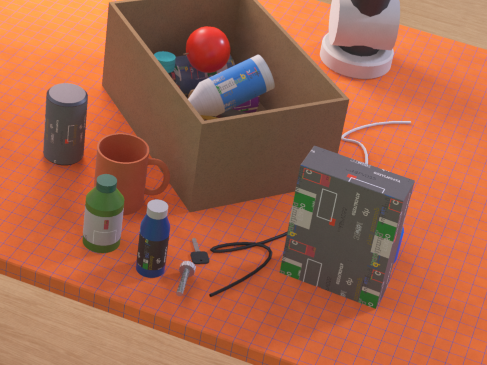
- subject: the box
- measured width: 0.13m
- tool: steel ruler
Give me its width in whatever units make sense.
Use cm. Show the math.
Real size = 13.0 cm (your figure)
So the width is 13.0 cm.
